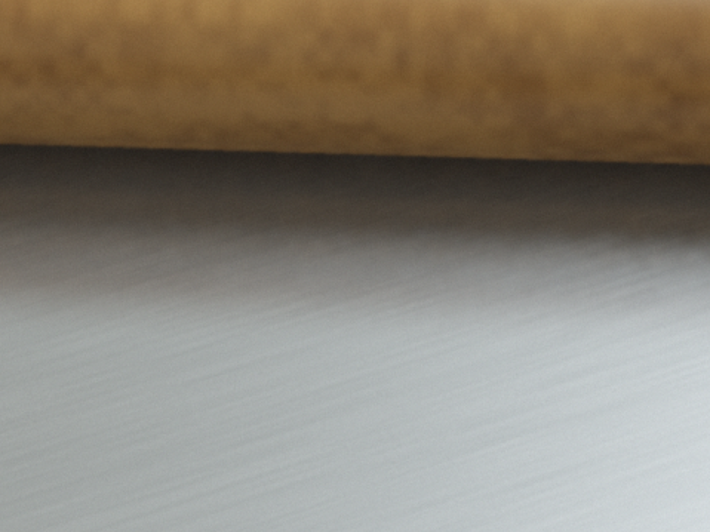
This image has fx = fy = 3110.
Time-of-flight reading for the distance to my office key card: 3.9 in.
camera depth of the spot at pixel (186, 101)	15.1 in
